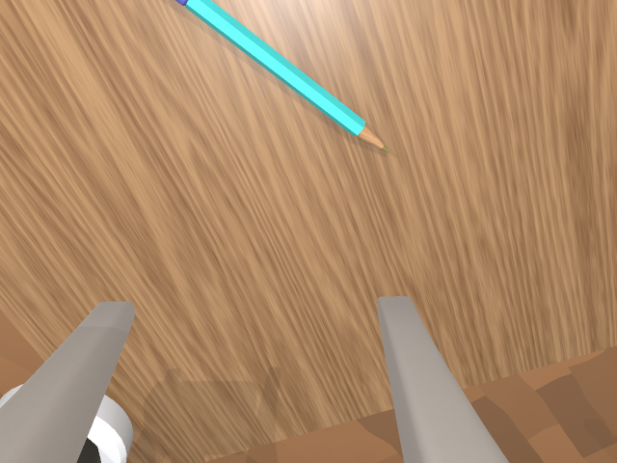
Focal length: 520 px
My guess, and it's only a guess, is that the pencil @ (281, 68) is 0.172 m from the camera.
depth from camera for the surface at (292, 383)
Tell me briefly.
Around 0.332 m.
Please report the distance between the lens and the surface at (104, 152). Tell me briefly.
Approximately 0.251 m.
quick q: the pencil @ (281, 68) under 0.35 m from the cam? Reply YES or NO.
YES
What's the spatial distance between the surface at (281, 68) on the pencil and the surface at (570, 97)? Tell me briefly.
It comes to 0.138 m.
